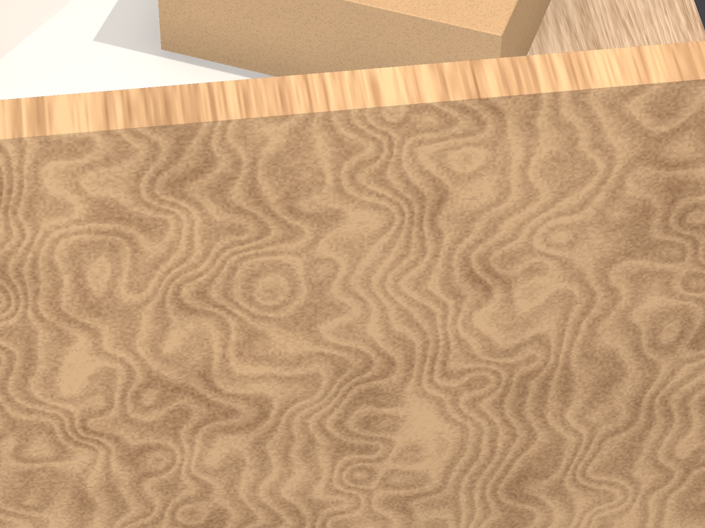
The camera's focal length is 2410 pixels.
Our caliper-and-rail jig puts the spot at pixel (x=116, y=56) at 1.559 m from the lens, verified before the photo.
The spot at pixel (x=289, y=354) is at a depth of 0.928 m.
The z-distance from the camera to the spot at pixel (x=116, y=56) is 1.559 m.
